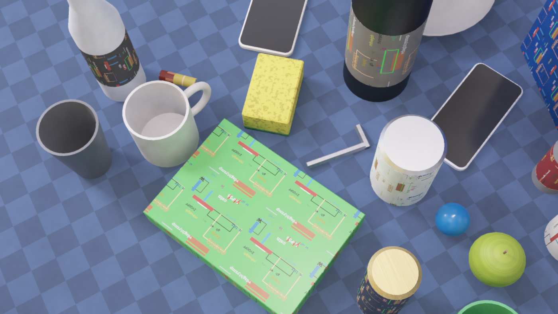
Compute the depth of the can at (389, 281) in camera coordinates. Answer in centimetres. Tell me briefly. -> Roughly 62.8 cm from the viewpoint.
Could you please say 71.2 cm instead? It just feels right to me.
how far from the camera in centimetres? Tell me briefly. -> Somewhere near 62.8 cm.
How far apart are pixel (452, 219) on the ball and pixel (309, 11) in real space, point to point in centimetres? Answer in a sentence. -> The distance is about 35.7 cm.
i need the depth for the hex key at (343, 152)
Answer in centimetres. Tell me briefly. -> Close to 81.9 cm.
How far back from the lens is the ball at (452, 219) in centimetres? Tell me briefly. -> Close to 75 cm.
